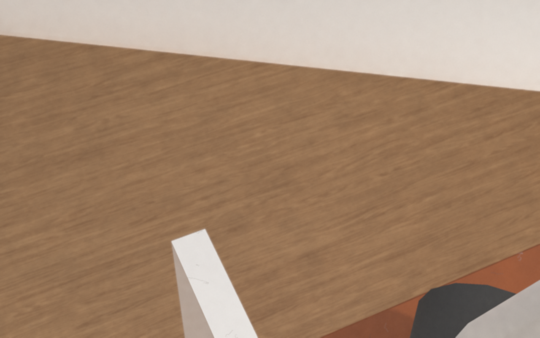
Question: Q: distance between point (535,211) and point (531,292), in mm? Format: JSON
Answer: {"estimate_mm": 1252}

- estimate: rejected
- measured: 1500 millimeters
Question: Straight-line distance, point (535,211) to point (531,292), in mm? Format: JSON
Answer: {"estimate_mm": 1500}

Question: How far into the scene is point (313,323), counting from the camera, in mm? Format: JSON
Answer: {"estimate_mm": 1648}

